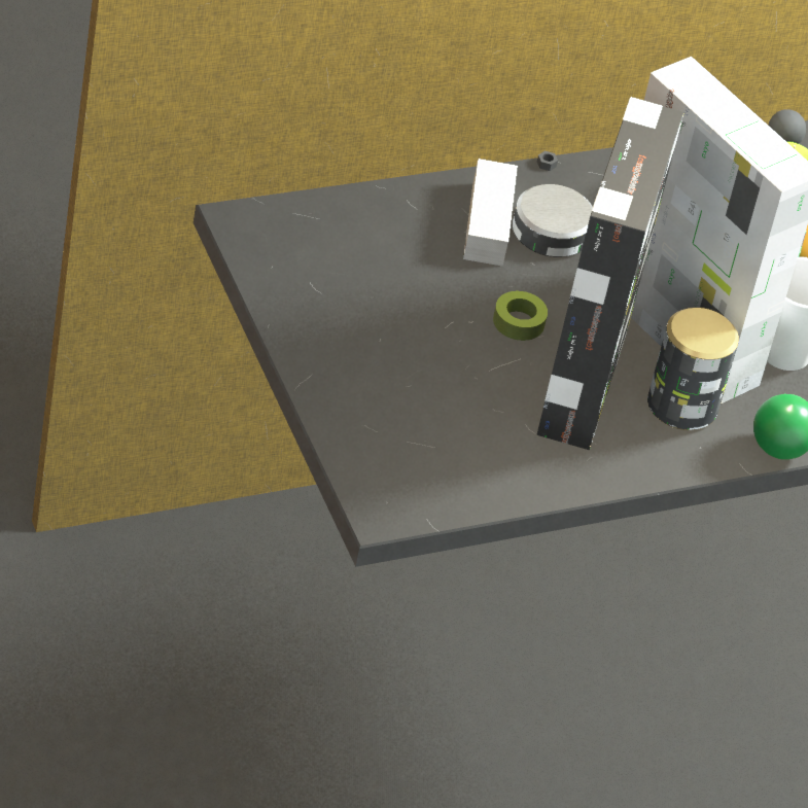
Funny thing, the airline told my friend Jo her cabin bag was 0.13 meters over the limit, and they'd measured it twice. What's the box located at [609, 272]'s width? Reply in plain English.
I'd put it at 0.06 meters.
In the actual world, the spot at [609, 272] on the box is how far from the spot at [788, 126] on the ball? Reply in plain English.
~0.59 meters
